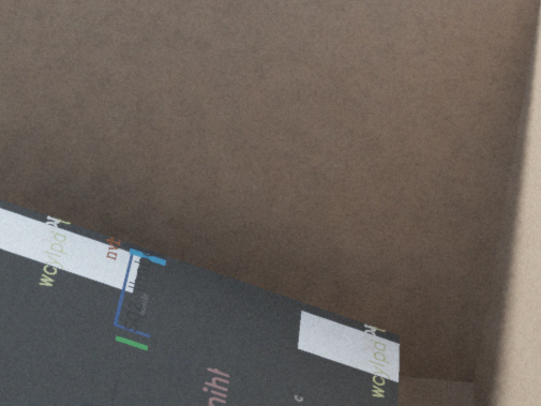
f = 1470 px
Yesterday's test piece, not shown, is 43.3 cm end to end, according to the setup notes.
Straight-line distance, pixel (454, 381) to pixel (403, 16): 15.4 cm.
